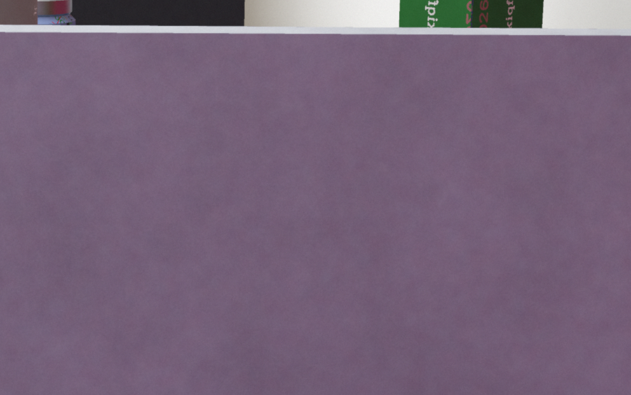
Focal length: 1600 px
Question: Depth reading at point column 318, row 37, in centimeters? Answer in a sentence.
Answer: I'd estimate 52.9 cm.

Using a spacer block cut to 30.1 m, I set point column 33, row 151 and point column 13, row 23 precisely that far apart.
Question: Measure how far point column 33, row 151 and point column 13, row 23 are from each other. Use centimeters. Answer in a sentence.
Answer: It looks closer to 30.1 cm, so I'd double-check that 30.1 m.

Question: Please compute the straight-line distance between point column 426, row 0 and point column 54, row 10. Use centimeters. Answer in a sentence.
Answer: The distance is about 35.9 cm.

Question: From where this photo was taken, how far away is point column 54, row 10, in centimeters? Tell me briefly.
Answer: Close to 129.2 cm.

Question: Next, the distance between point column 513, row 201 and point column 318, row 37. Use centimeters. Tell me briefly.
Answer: Approximately 9 cm.

